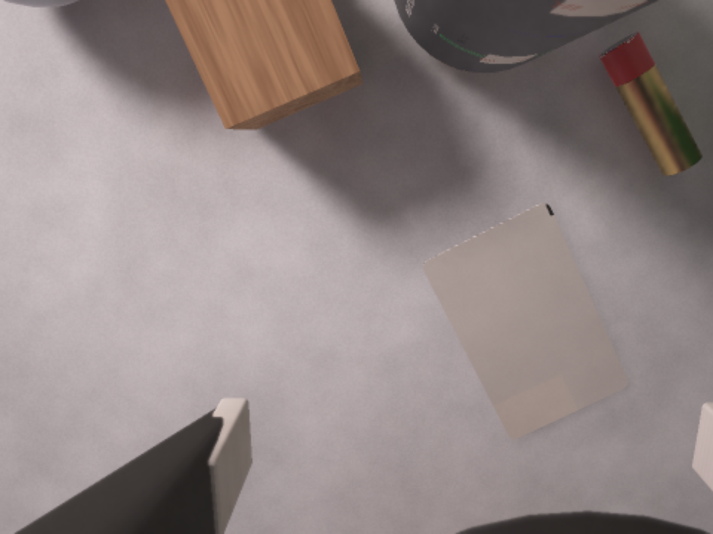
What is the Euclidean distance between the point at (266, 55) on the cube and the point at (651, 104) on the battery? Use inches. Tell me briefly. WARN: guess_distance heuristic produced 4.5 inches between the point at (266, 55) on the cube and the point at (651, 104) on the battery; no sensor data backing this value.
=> roughly 5.1 inches
